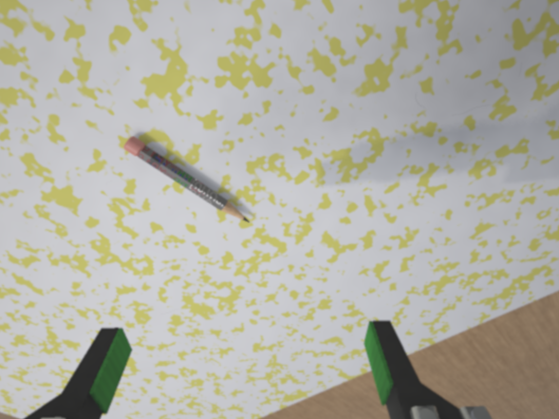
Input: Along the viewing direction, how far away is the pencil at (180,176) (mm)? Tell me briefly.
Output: Close to 179 mm.
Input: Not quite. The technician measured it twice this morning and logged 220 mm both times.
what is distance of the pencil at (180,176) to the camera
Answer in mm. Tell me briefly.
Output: According to the information above, 220 mm.
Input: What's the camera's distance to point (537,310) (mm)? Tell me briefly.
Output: The depth is 1615 mm.
